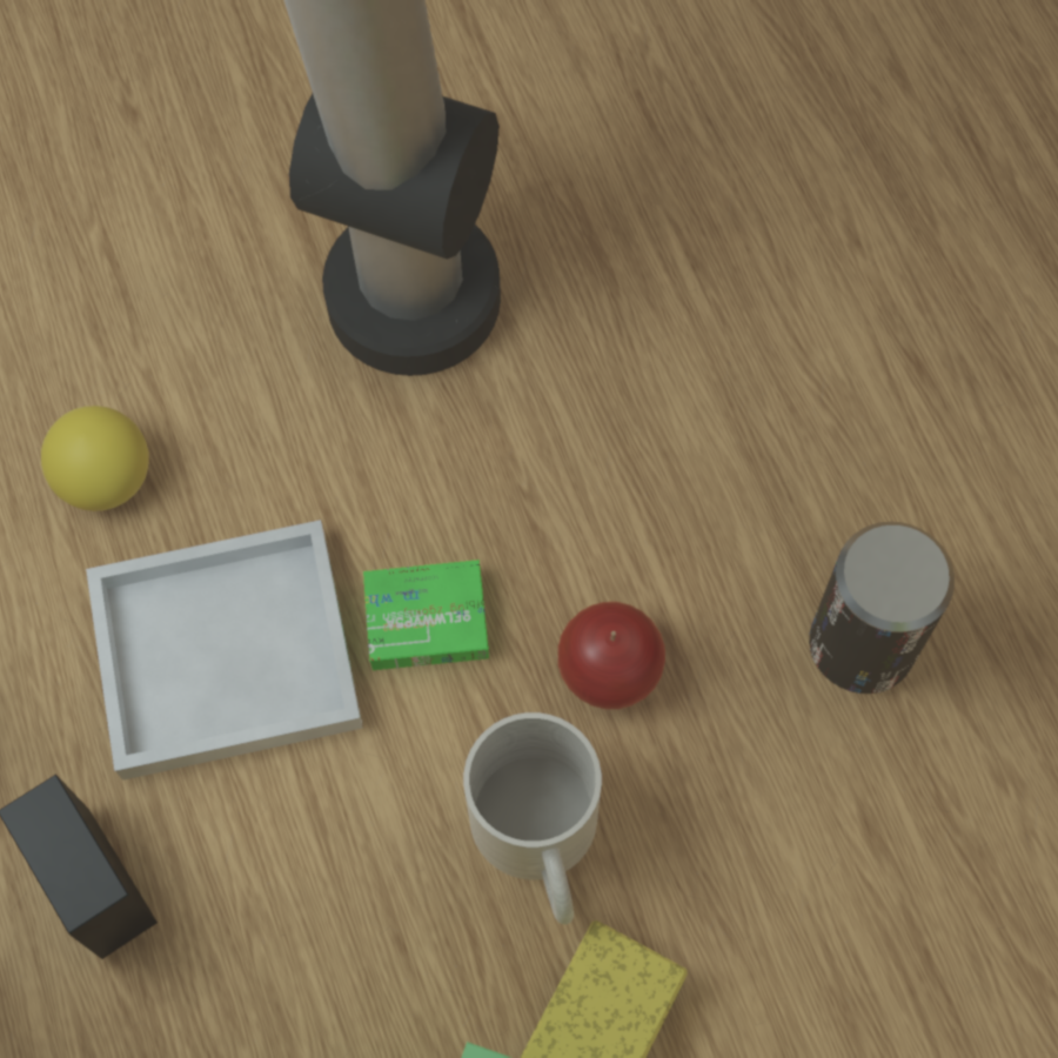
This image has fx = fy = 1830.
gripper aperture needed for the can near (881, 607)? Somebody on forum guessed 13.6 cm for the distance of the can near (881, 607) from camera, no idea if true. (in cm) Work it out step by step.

Depth ≈ 101.8 cm
Endpoints: (826, 586), (933, 629)
Span in pixels = sqrt((933 - 826)^2 + (629 - 586)^2) = 115 px
Real span = depth * span in pixels / focal length = 101.8 * 115 / 1830 = 6.4 cm
